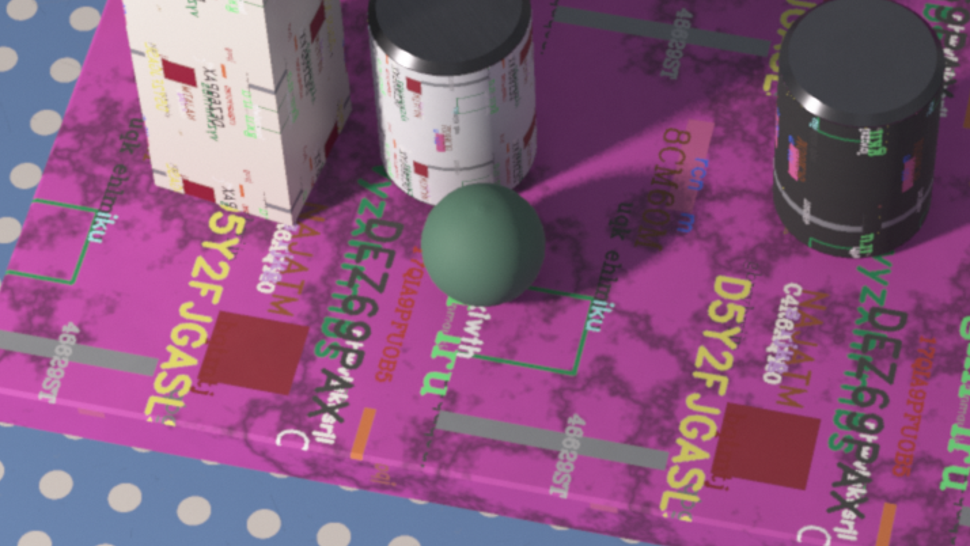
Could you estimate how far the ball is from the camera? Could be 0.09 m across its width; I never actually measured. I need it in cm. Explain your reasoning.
Actual size: about 5.5 cm
Edge pixels: (421, 244), (544, 244)
Size in pixels = 544 - 421 = 123 px
Focal length: about 3780 px
Distance from the camera = focal length * actual size / size in pixels = 3780 * 5.5 / 123 = 169.0 cm
